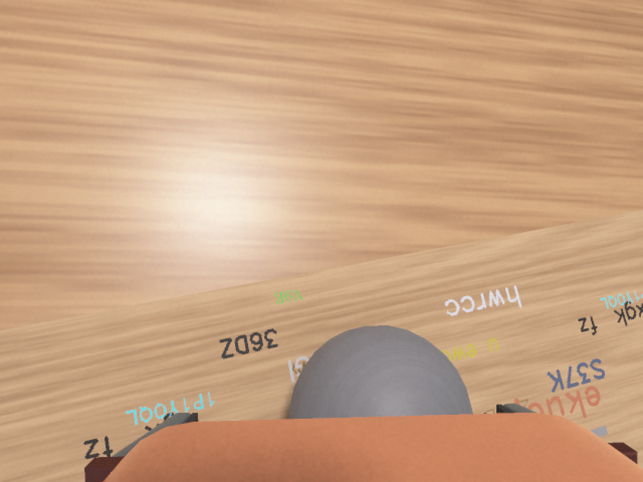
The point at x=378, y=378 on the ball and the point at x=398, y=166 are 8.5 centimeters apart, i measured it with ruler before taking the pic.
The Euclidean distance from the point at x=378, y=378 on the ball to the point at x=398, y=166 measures 8.5 centimeters.
